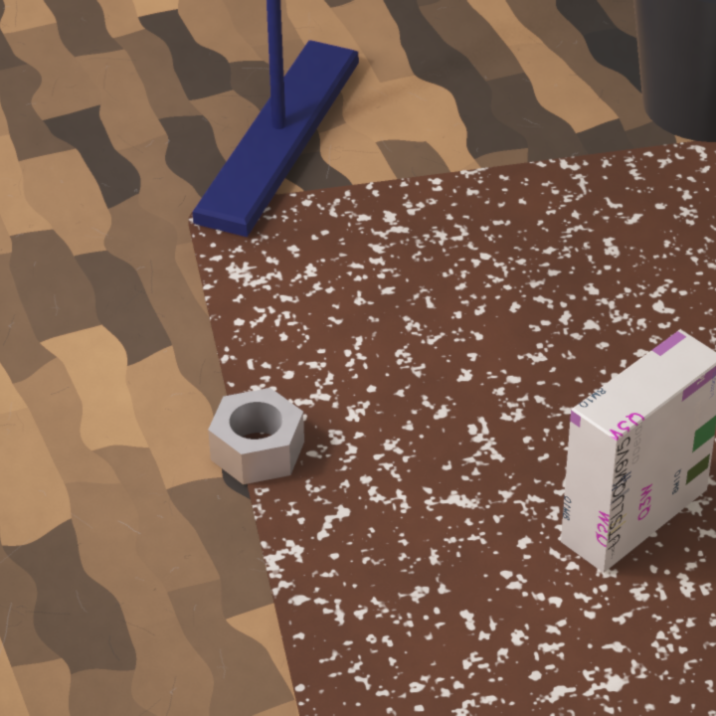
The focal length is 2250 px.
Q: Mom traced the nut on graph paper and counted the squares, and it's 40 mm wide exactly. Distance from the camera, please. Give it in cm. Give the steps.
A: Actual size = 4.0 cm, as given
Edges: (210, 444), (304, 427)
Size in the image = sqrt((304 - 210)^2 + (444 - 427)^2) = 96 px
Distance = focal length * actual size / size in the image = 2250 * 4.0 / 96 = 93.8 cm
